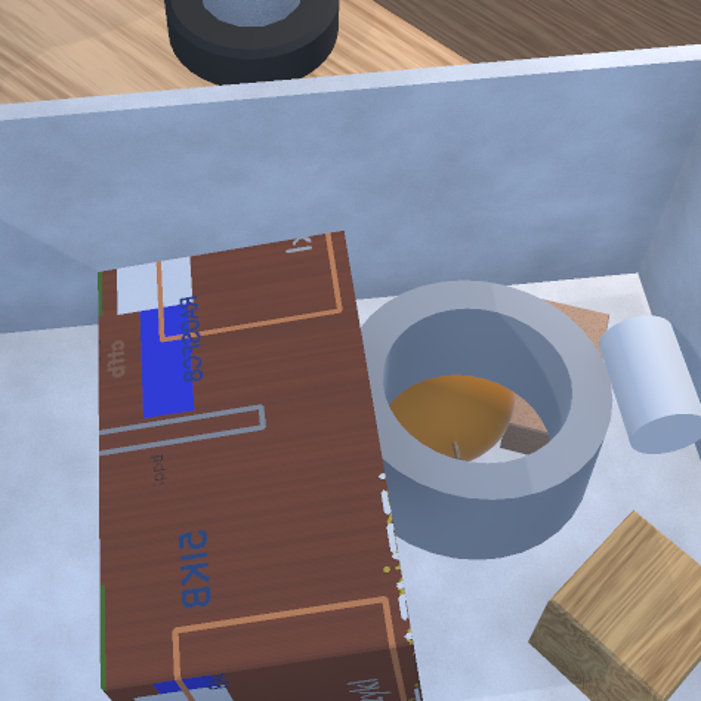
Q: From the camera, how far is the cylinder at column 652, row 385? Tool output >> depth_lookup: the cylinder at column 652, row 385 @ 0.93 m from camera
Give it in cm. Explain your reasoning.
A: Distance: about 93.0 cm (as stated)
Answer: 93.0 cm
